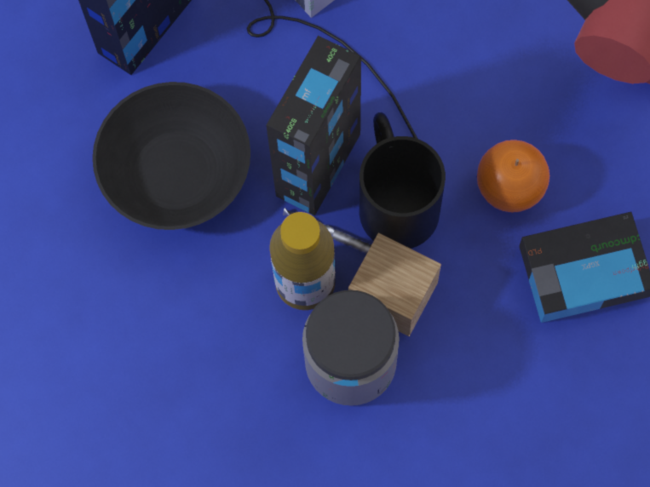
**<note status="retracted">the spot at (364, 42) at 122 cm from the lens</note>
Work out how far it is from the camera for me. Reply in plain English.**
The spot at (364, 42) is at a depth of 143 cm.

